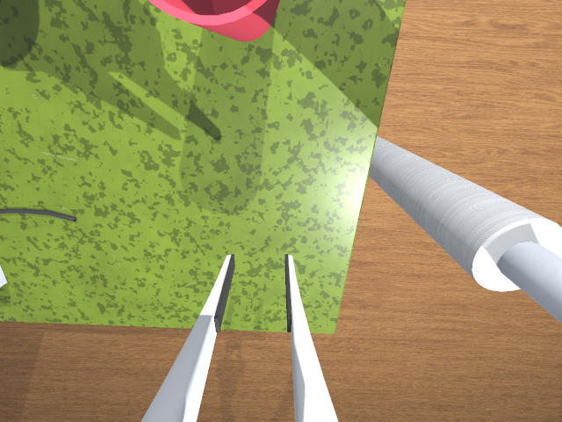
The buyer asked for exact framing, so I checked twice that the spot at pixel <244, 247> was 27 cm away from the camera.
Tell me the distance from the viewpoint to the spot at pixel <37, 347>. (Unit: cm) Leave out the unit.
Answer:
164.6
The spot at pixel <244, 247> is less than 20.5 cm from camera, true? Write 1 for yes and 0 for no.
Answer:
0
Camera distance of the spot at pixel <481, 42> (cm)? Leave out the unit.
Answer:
94.8
